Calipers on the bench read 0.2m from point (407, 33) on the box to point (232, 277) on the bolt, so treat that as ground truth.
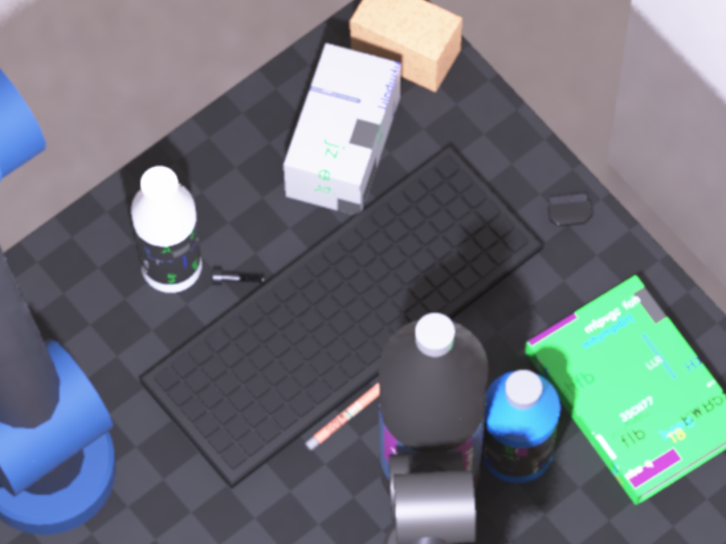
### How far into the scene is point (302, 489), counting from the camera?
Around 2m.

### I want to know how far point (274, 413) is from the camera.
Around 2.01m.

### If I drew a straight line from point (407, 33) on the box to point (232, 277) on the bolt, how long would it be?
0.2m.

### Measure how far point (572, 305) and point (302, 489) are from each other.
Around 0.22m.

